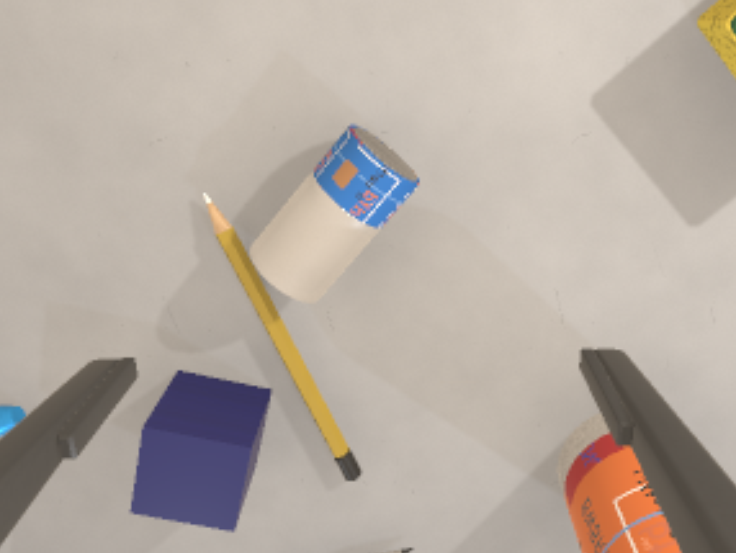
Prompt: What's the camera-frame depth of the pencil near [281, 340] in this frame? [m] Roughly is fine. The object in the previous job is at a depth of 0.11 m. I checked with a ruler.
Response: 0.28

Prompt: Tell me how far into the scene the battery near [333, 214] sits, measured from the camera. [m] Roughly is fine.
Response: 0.24

